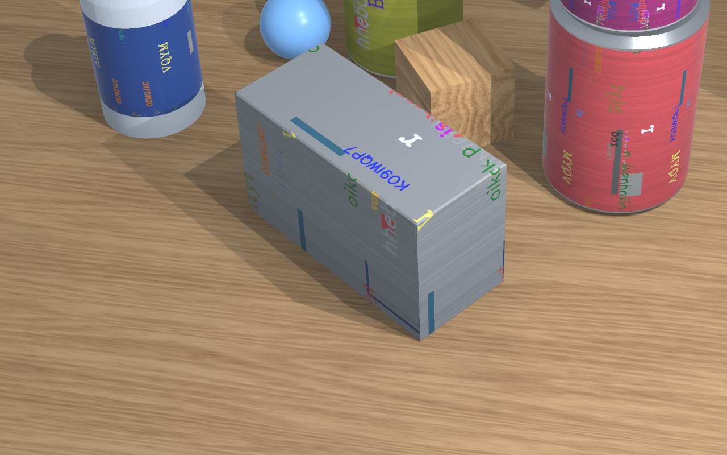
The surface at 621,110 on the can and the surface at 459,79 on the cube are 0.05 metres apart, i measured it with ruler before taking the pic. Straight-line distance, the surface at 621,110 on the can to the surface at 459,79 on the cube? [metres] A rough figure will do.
0.05 metres.
